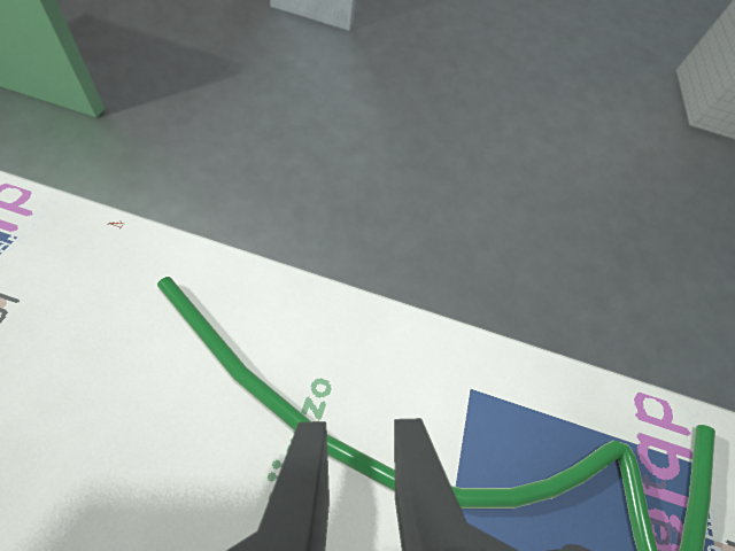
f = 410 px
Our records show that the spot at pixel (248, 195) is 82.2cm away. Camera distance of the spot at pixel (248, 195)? 82.2cm
